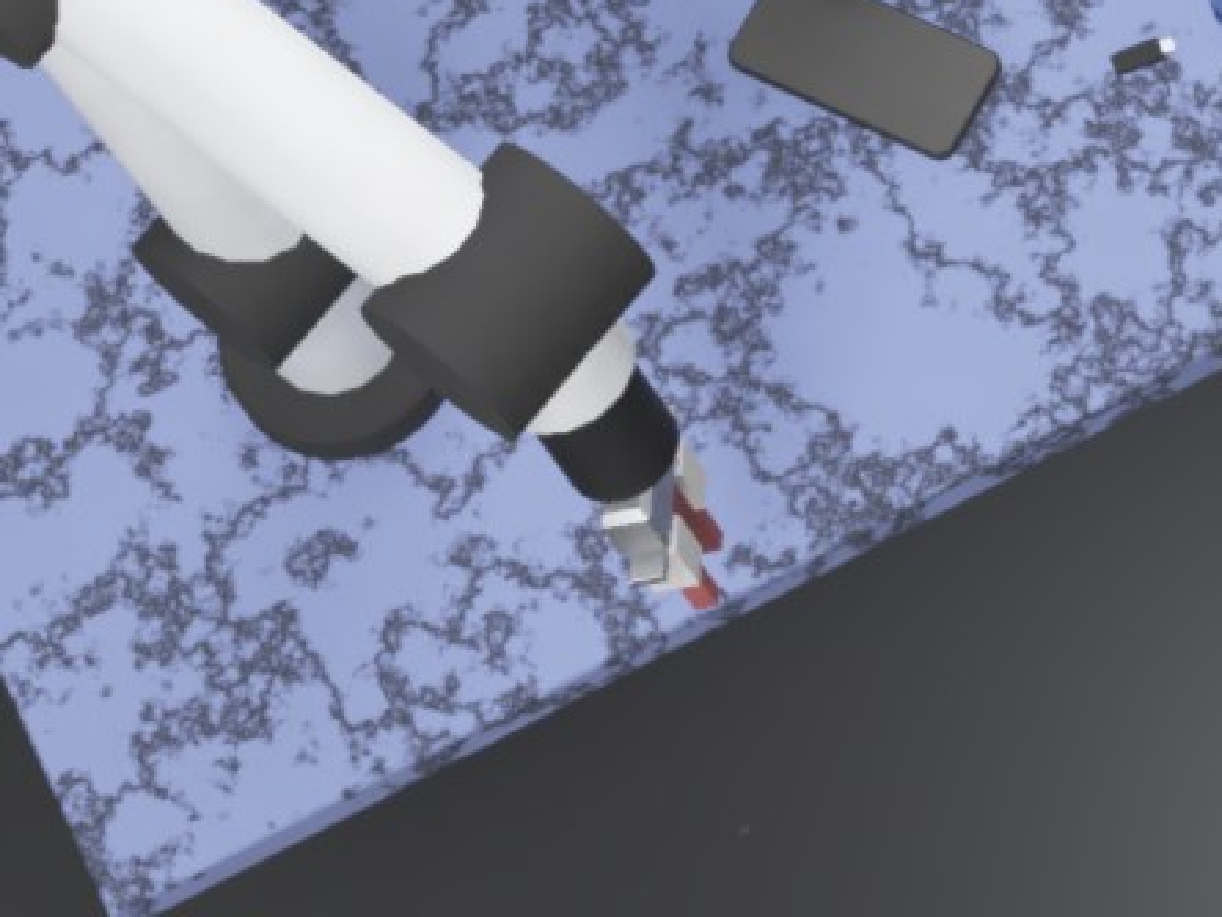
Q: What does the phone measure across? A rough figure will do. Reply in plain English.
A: Somewhere near 7 cm.
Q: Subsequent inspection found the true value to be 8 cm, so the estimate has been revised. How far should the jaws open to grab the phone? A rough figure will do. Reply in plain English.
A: That's given as 8 cm.
